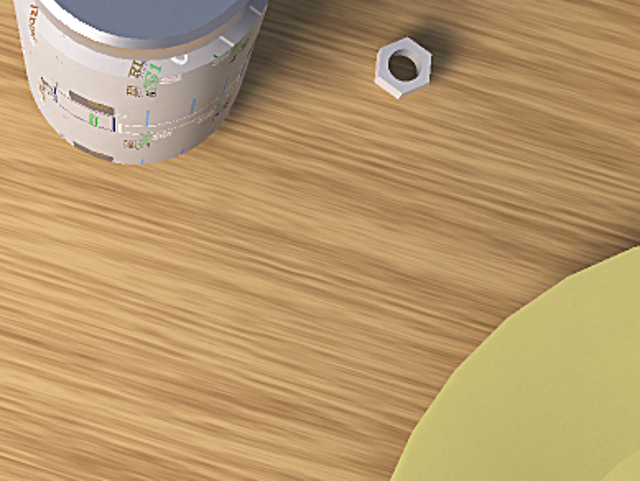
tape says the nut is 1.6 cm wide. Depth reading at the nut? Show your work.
Actual size = 1.6 cm (given)
Endpoints: (380, 51), (425, 84)
Apparent size = sqrt((425 - 380)**2 + (84 - 51)**2) = 56 px
Focal length ~ 1740 px
Depth = focal length * actual size / apparent size = 1740 * 1.6 / 56 = 49.7 cm
